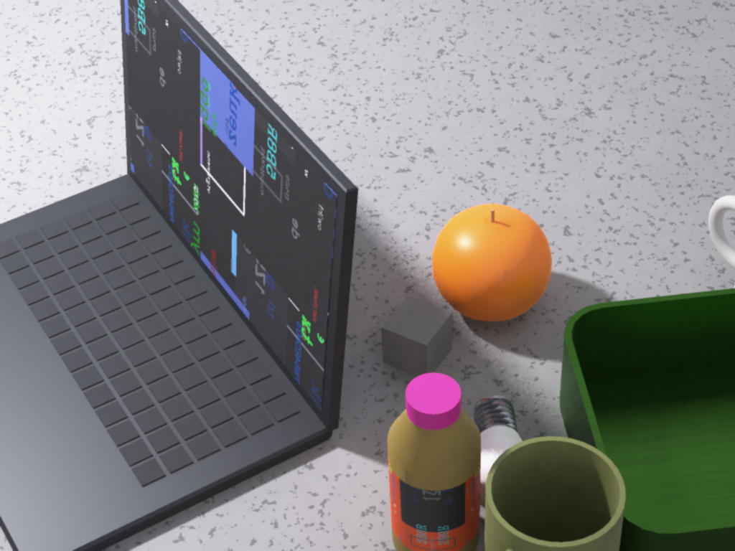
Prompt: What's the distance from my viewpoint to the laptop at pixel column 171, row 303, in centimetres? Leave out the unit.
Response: 101.5

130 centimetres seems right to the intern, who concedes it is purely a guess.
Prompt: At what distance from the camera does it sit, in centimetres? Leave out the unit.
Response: 101.5

